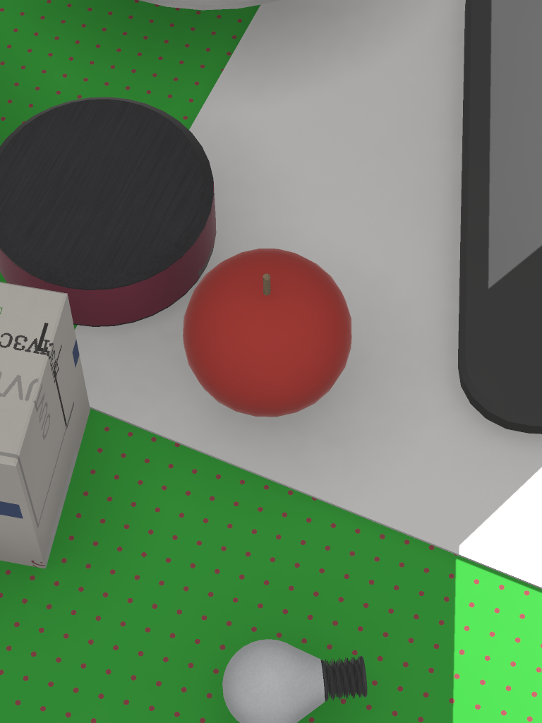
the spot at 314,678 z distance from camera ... 59.6 centimetres
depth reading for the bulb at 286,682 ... 59.1 centimetres
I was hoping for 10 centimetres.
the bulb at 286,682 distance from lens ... 59.1 centimetres
